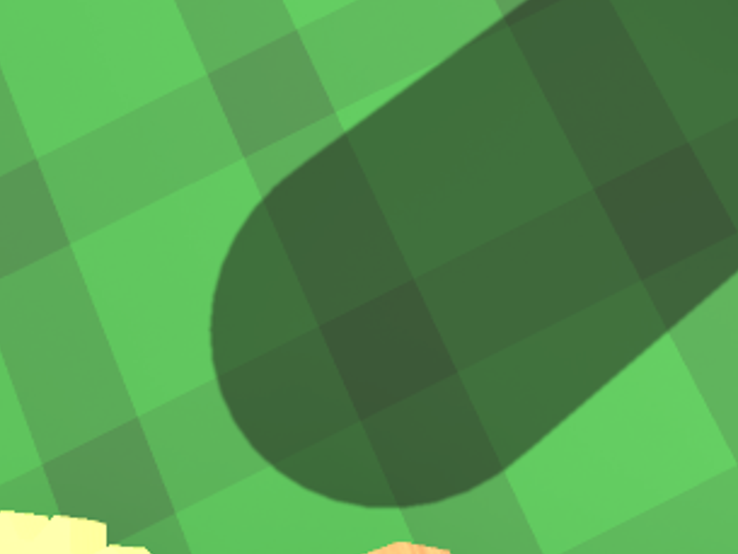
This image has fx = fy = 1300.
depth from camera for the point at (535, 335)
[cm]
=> Its depth is about 20 cm.
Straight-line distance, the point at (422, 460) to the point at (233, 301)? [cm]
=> My estimate is 4.1 cm.
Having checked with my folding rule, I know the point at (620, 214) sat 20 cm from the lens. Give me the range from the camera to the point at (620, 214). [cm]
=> No need to estimate: it's 20 cm.
